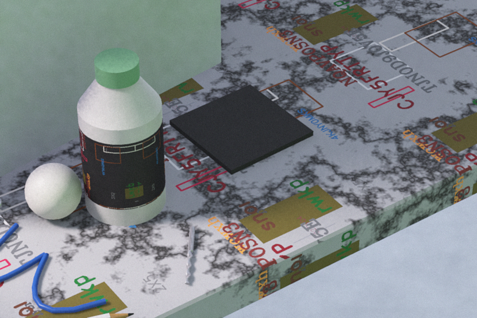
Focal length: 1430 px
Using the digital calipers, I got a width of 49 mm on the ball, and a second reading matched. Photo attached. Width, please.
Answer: 49 mm.
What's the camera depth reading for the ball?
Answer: 1248 mm.
